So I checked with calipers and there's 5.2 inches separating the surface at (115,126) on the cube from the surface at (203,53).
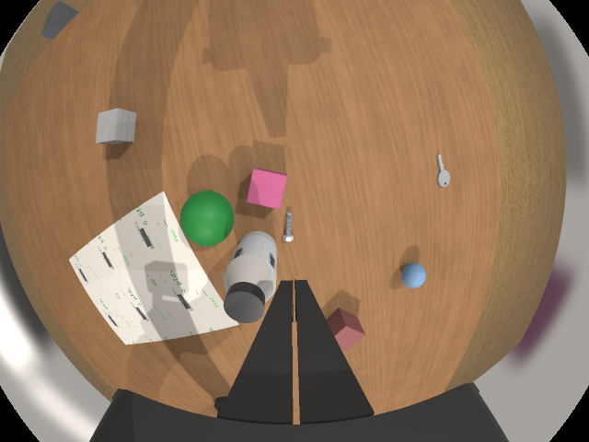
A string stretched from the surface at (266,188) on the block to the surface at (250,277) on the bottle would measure 3.3 inches.
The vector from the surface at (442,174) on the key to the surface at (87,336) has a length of 31.6 inches.
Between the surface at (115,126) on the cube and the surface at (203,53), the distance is 5.2 inches.
